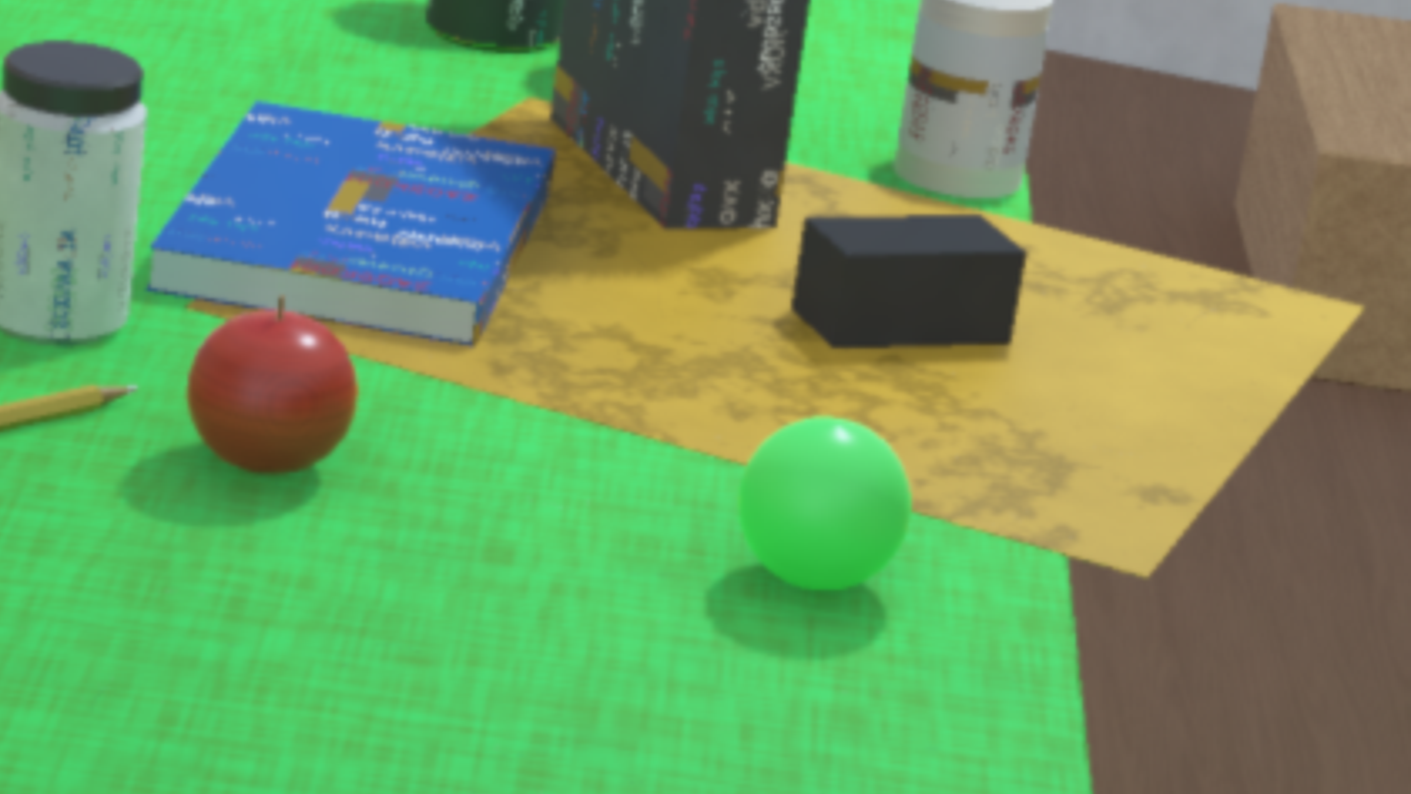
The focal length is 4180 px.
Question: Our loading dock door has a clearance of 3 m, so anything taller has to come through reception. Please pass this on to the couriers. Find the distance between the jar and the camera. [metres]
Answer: 1.74 m.

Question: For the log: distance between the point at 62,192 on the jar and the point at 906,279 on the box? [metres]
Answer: 0.39 m.

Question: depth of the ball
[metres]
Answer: 1.58 m.

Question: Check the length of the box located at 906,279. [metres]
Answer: 0.1 m.

